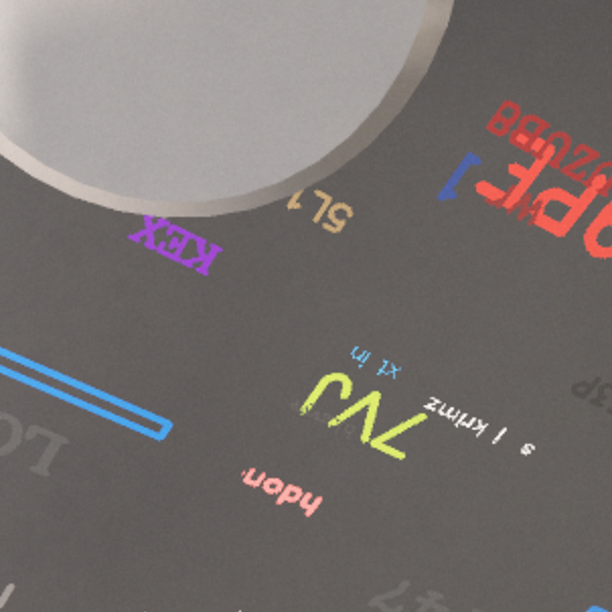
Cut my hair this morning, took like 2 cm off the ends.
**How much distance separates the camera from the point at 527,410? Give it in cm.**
about 31 cm

